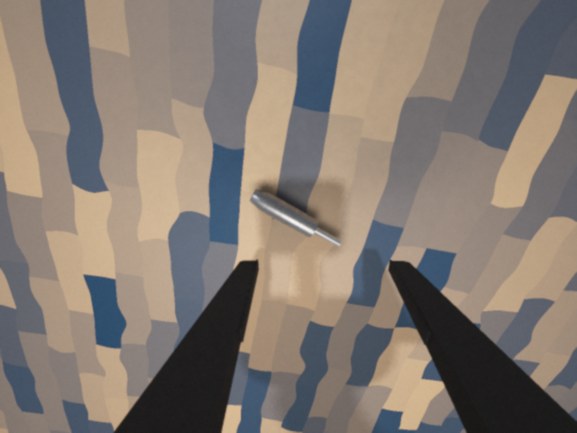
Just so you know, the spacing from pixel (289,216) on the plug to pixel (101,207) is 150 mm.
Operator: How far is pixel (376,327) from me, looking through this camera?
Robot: The depth is 267 mm.
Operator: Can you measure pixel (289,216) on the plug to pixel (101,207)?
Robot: Straight line: 150 mm.
